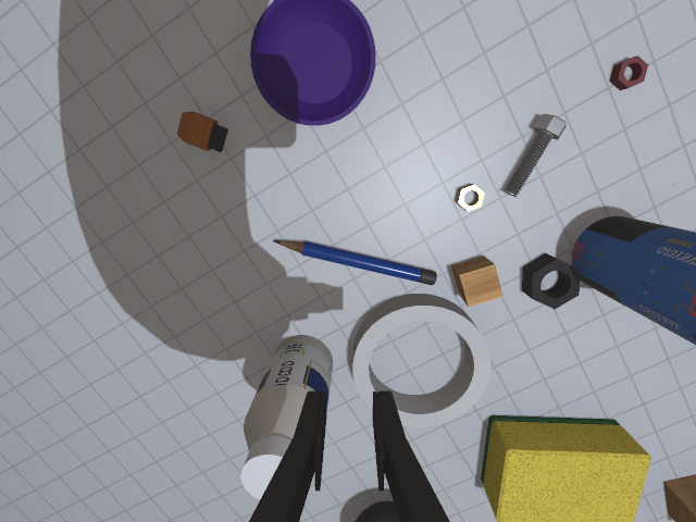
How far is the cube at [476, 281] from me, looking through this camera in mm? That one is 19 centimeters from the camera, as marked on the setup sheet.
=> 190 mm
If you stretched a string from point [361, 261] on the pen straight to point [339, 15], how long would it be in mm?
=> approx. 117 mm
